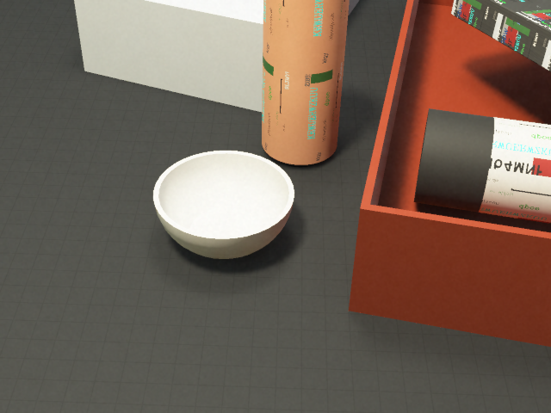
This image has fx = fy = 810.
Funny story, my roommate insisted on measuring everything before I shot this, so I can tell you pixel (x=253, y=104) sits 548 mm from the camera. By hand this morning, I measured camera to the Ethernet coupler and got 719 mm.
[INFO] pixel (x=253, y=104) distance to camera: 548 mm.
